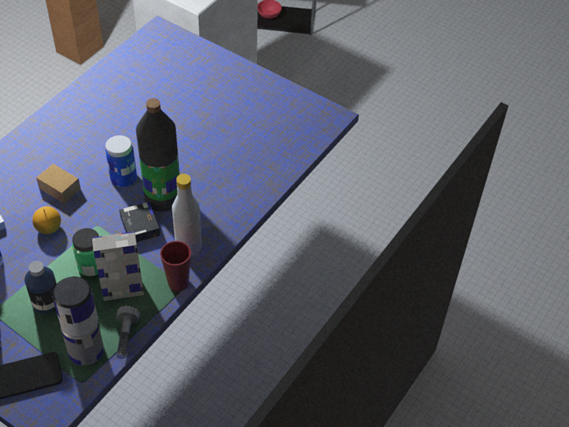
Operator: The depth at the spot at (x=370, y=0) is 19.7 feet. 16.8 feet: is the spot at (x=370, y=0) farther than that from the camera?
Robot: yes
